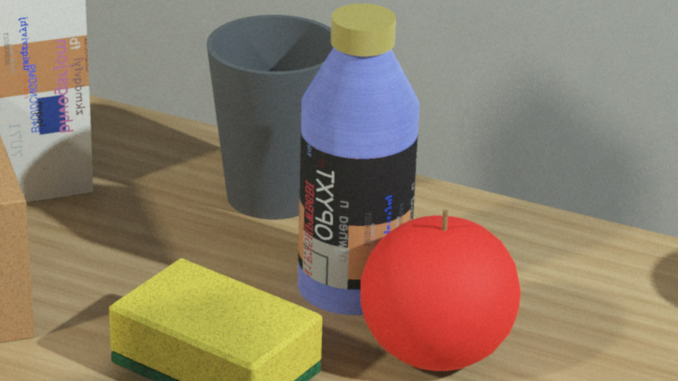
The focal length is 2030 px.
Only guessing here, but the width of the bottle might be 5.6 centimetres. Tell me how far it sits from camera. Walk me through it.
Actual size ≈ 5.5 cm
Edge pixels: (300, 157), (416, 161)
Size in pixels = √((416 − 300)² + (161 − 157)²) = 116 px
Depth = focal length × actual size / size in pixels = 2030 × 5.5 / 116 = 96.2 cm
